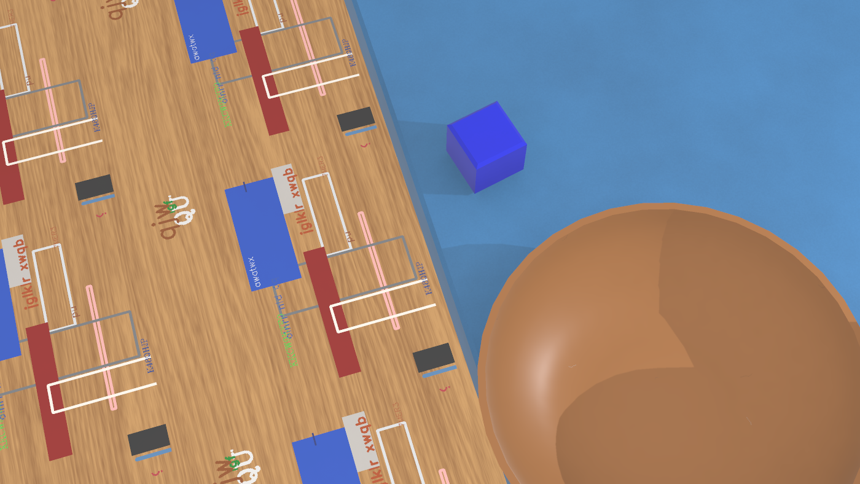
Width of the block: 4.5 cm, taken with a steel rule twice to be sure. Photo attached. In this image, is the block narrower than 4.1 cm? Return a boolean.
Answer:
false
